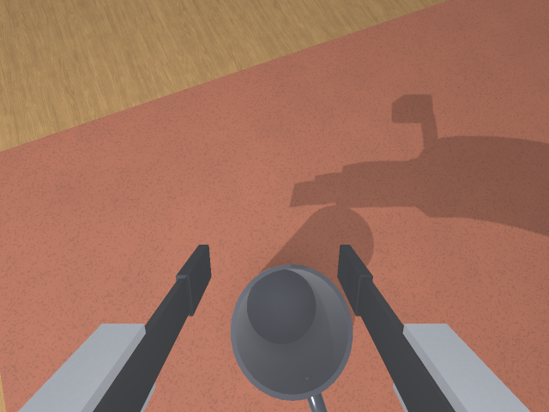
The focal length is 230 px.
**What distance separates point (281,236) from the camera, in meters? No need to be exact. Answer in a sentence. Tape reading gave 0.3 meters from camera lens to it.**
The camera sees point (281,236) at a depth of 0.3 meters.

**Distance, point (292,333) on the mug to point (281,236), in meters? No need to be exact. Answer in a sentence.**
As the crow flies, point (292,333) on the mug to point (281,236) is 0.11 meters.

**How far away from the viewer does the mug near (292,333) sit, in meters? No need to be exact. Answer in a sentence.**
The distance between the lens and the mug near (292,333) is 0.27 meters.

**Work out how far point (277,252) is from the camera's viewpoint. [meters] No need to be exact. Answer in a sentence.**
The camera is separated from point (277,252) by 0.29 meters.

